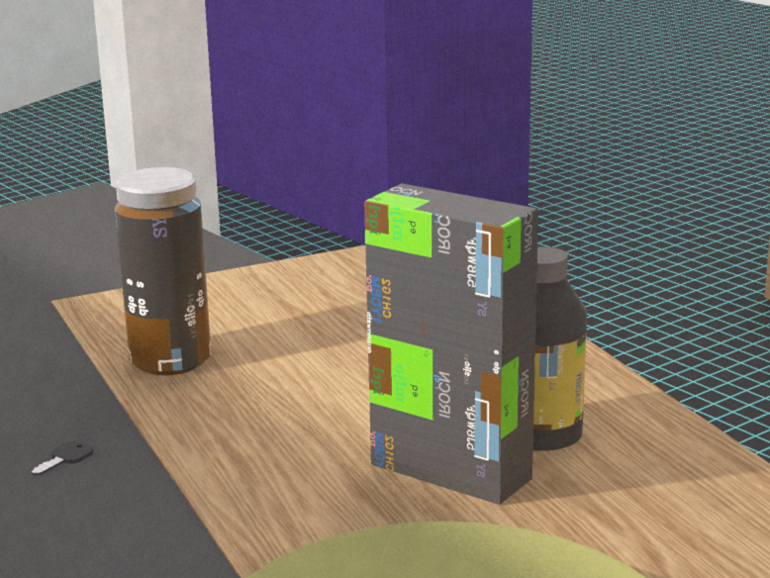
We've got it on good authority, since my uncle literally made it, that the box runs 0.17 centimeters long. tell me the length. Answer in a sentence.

That 0.17 centimeters doesn't fit this picture. I'd estimate 18.2 centimeters.

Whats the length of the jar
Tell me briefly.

14.9 centimeters end to end.

